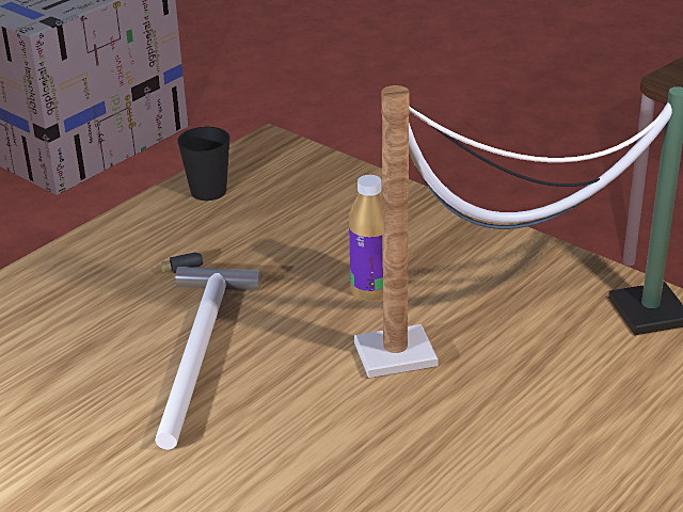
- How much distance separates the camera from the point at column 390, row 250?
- Approx. 151 centimetres.
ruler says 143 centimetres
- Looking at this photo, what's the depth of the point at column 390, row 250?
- 143 centimetres.
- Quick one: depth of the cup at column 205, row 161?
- Approx. 178 centimetres.
